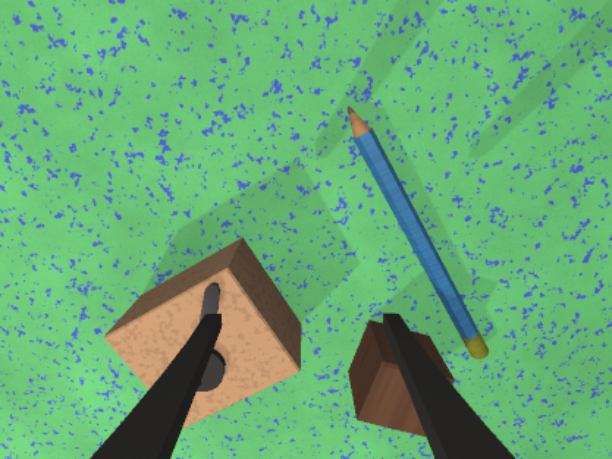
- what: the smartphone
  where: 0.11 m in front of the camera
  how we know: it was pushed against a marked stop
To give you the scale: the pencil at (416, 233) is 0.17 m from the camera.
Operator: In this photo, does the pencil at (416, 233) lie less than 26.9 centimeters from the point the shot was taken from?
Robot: Yes.
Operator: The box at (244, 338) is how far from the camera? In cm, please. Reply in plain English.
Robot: The box at (244, 338) sits 15.3 centimeters from the camera.
